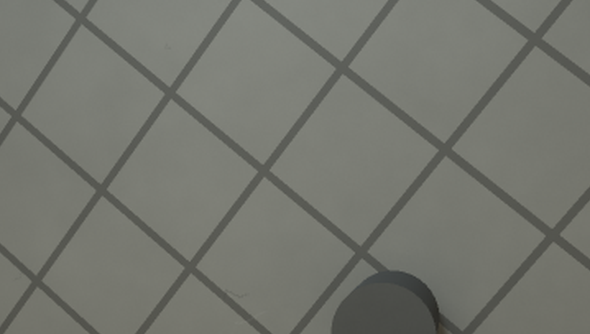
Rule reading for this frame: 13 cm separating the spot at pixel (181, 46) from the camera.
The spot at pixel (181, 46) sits 13 cm from the camera.
